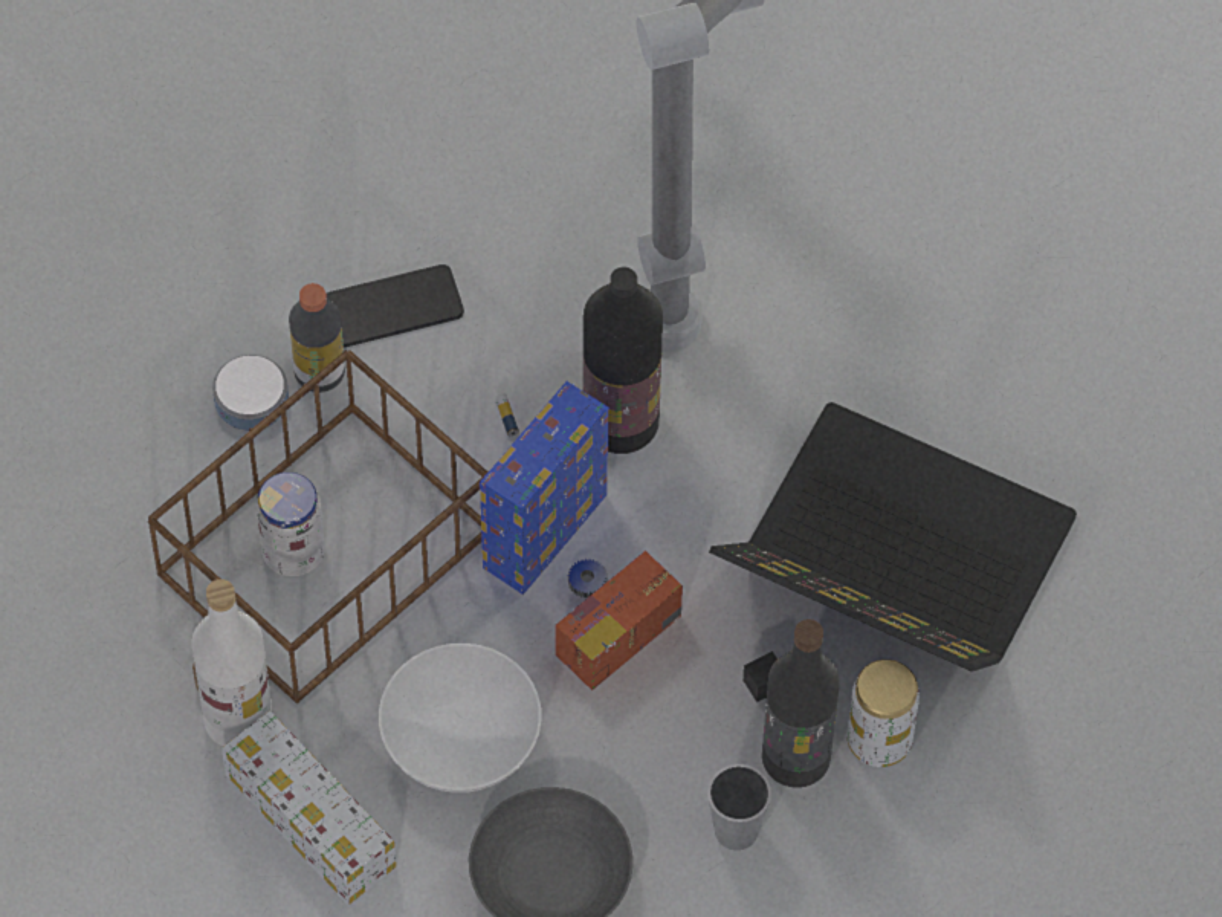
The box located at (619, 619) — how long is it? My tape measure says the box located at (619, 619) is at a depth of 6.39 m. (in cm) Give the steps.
Depth = 639.0 cm (from the question)
Edge pixels: (565, 664), (671, 576)
Apparent size = sqrt((671 - 565)**2 + (664 - 576)**2) = 138 px
Focal length ~ 4580 px
Actual size = depth * apparent size / focal length = 639.0 * 138 / 4580 = 19.3 cm
